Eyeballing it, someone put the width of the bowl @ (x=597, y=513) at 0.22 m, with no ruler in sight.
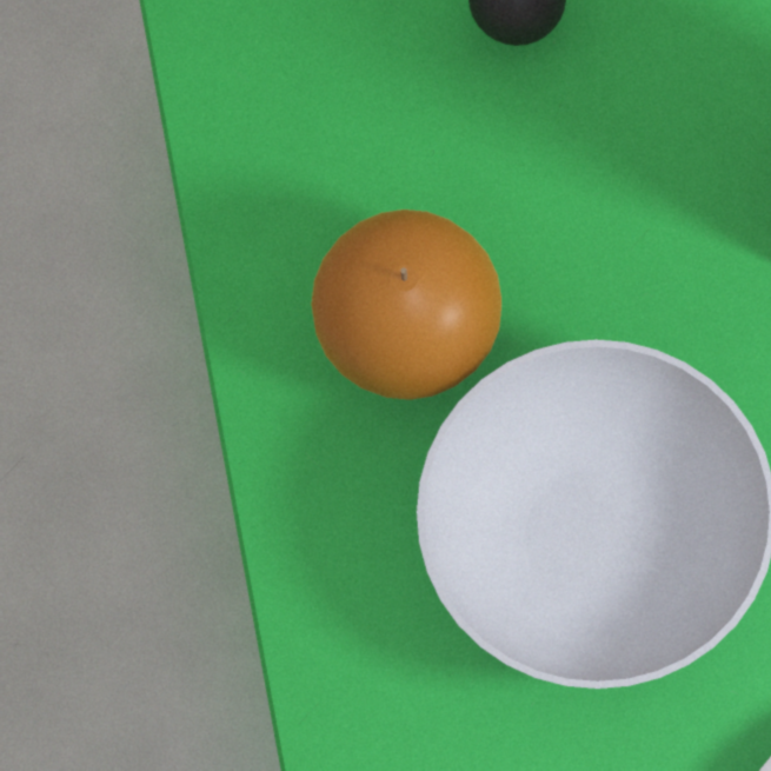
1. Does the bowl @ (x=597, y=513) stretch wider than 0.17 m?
no
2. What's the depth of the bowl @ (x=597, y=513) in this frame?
1.85 m
